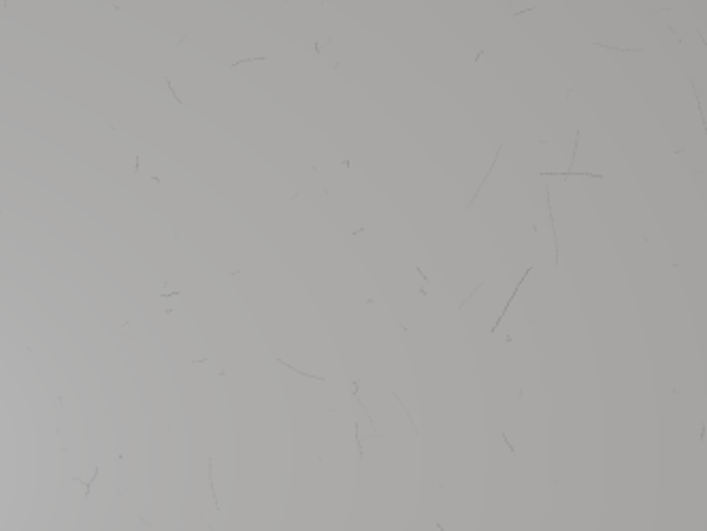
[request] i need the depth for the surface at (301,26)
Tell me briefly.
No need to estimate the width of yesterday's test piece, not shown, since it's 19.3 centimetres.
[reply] It's 23.9 centimetres away.
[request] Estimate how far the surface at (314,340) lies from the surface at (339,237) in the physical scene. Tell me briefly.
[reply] Just about 2.7 centimetres.
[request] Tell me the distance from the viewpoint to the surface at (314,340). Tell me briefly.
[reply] Approximately 22.4 centimetres.
